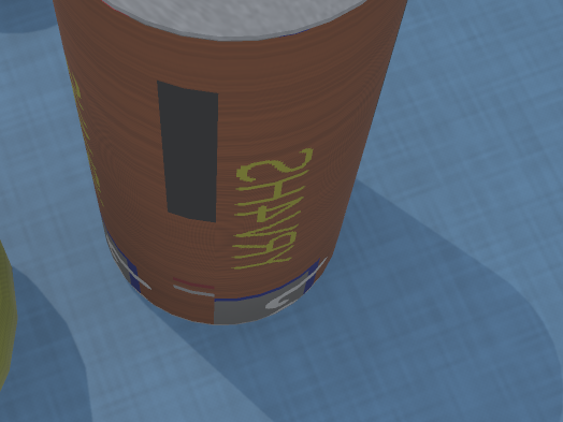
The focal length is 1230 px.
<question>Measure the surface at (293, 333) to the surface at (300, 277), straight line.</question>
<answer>In the real scene, the surface at (293, 333) and the surface at (300, 277) are separated by 2.3 cm, point to point.</answer>
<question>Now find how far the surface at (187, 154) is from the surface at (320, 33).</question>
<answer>Between the surface at (320, 33) and the surface at (187, 154), the distance is 3.7 cm.</answer>
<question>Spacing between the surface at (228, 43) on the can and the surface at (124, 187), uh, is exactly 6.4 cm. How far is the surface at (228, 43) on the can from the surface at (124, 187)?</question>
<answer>Measured in 3D, the distance from the surface at (228, 43) on the can to the surface at (124, 187) is 6.4 cm.</answer>
